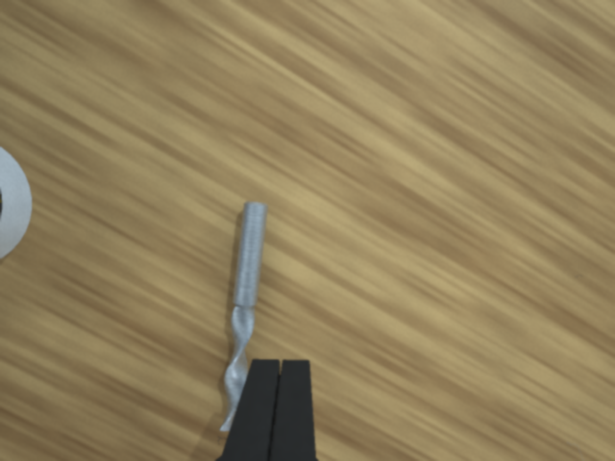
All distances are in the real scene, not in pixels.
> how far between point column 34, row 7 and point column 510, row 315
roughly 0.212 metres
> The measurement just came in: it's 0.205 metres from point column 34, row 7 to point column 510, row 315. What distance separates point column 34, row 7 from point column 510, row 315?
0.205 metres
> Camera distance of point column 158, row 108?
roughly 0.137 metres
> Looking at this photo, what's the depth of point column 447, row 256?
roughly 0.147 metres
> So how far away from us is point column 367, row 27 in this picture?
roughly 0.14 metres
